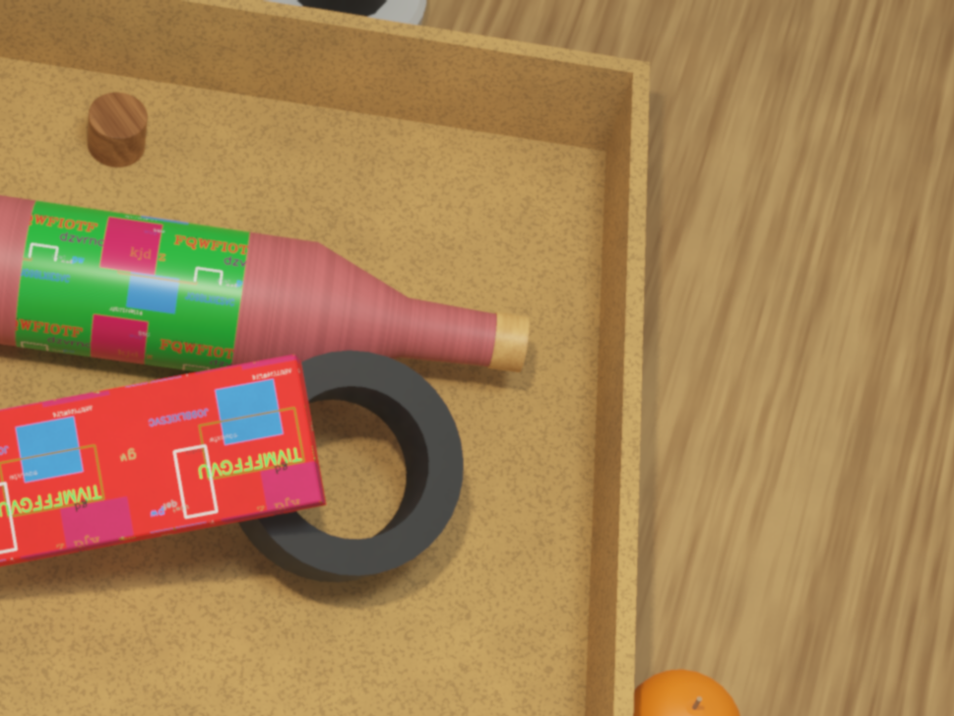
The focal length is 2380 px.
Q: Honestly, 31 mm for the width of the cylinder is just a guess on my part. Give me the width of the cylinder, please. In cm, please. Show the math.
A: Distance from the camera ≈ 130.0 cm
Edge pixels: (87, 128), (145, 131)
Size in the image = sqrt((145 - 87)^2 + (131 - 128)^2) = 58 px
Real size = distance from the camera * size in the image / focal length = 130.0 * 58 / 2380 = 3.2 cm
